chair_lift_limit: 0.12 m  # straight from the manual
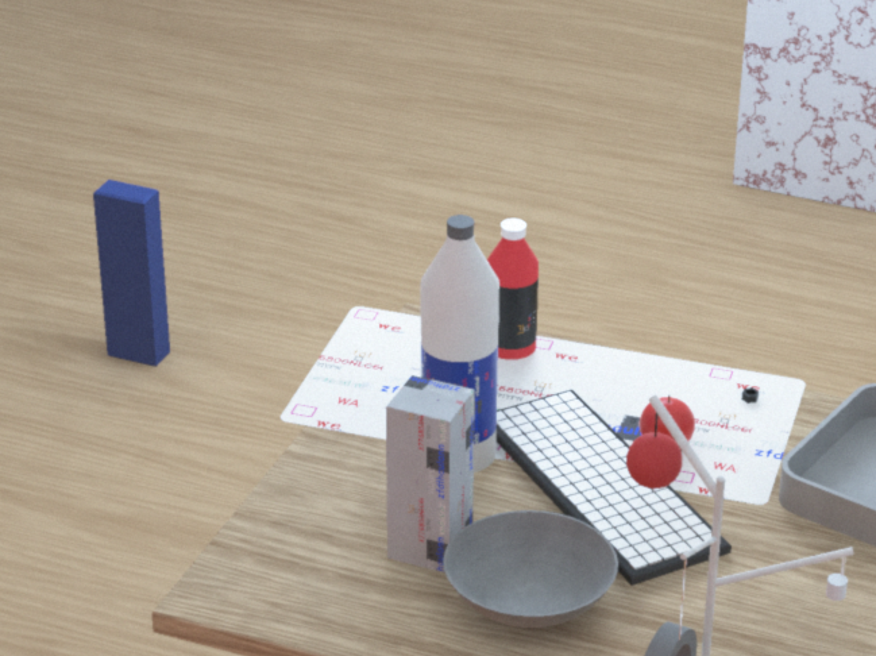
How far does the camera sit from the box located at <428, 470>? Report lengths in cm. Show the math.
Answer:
True span ≈ 21.2 cm
Opposite edges: (428, 567), (430, 379)
Span in the image = sqrt((430 - 428)^2 + (567 - 379)^2) = 188 px
Focal length ≈ 2330 px
Distance from the camera = focal length * true span / span in the image = 2330 * 21.2 / 188 = 262.7 cm
